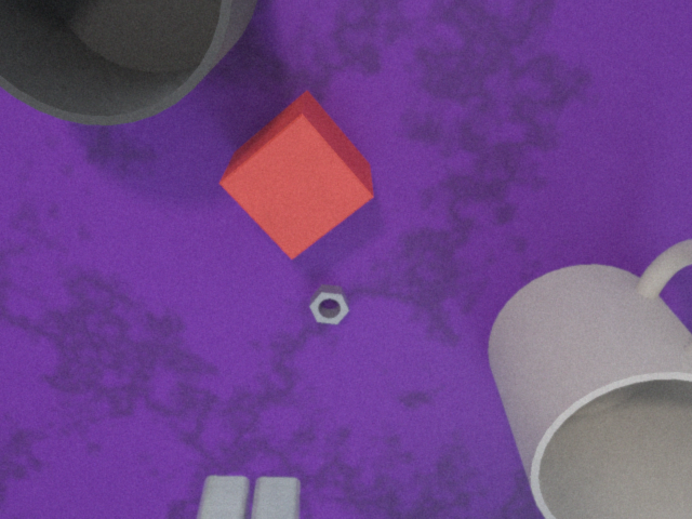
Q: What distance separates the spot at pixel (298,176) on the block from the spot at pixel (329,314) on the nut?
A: approx. 9 centimetres
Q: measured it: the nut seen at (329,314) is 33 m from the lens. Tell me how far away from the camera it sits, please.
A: I think there's been a mix-up: it looks like 33 centimetres, not 33 m.
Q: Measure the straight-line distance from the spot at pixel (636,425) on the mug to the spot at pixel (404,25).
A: approx. 21.6 centimetres
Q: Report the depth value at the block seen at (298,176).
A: approx. 26.1 centimetres
